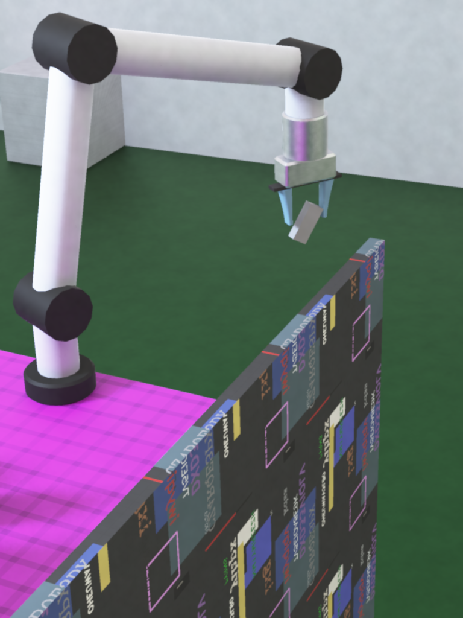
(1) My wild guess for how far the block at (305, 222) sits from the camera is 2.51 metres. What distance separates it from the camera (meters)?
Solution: Around 2.08 metres.
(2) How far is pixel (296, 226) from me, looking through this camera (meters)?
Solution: Around 2.08 metres.
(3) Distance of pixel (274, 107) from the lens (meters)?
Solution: Around 4.43 metres.
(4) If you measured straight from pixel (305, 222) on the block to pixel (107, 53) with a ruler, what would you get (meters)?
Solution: Around 0.53 metres.
